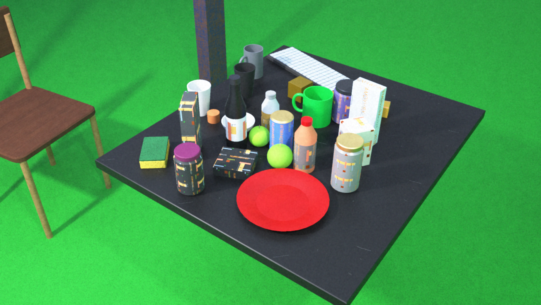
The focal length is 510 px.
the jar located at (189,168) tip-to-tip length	0.14 metres
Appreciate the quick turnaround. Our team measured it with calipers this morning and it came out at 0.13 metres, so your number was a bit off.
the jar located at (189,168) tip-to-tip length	0.13 metres
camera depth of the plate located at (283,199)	1.23 metres
